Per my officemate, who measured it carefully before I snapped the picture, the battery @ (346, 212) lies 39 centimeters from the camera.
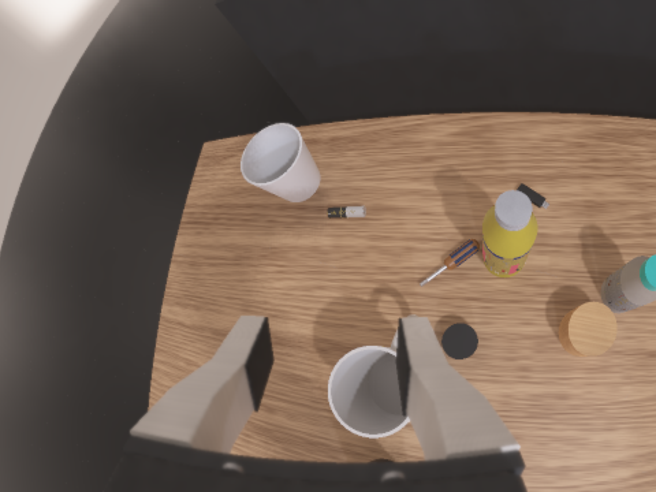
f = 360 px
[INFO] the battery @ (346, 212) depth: 39 centimeters
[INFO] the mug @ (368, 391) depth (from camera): 32.8 centimeters
